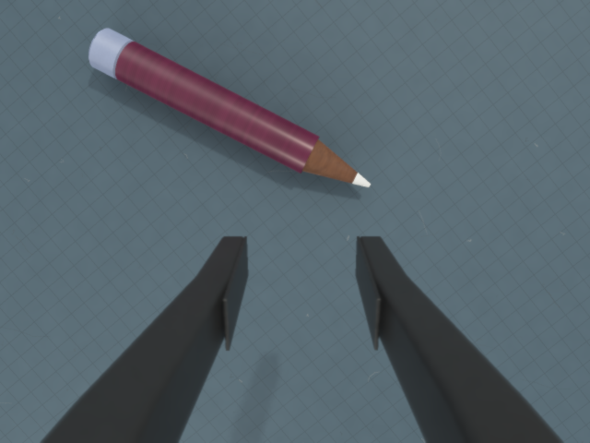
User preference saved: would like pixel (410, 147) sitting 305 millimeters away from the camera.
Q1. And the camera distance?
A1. 225 millimeters from the camera.

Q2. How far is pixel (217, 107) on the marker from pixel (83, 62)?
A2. The distance is about 70 millimeters.

